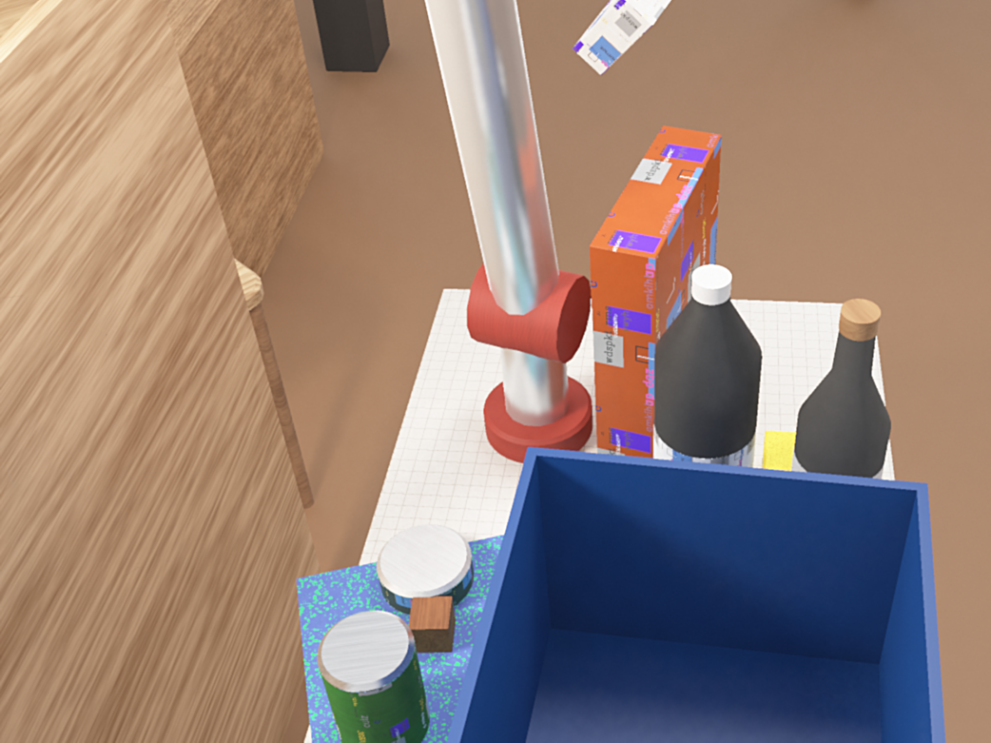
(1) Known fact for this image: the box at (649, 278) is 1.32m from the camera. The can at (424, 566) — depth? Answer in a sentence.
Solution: It's 1.39m away.
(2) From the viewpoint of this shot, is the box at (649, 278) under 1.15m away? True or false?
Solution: false
